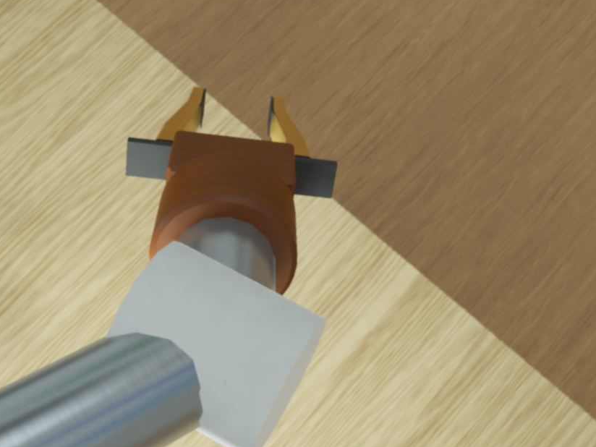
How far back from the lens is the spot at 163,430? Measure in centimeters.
It's about 35.5 centimetres away.
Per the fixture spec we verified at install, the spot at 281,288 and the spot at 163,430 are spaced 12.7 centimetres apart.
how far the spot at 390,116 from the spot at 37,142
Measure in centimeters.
92.4 centimetres
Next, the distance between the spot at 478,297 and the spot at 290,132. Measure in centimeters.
I get 110.6 centimetres.
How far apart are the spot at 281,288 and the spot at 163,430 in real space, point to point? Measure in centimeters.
It's 12.7 centimetres, as stated.
